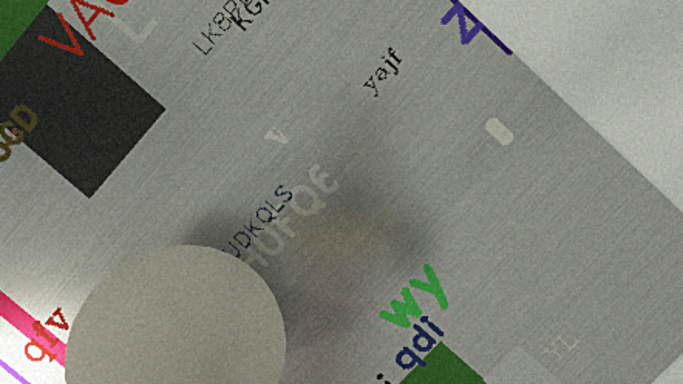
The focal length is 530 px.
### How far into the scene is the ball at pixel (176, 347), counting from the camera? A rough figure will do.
Somewhere near 14cm.

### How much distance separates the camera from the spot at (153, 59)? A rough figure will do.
About 19cm from the camera.

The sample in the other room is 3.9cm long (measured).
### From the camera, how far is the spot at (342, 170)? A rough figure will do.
The spot at (342, 170) sits about 20cm away.

